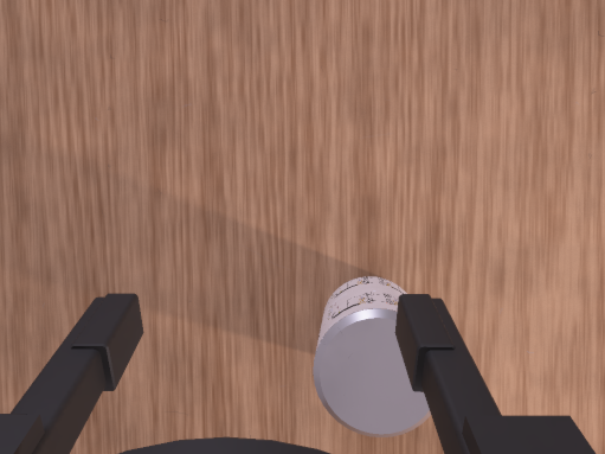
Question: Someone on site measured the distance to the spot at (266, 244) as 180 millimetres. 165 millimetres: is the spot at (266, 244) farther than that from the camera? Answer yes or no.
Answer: yes

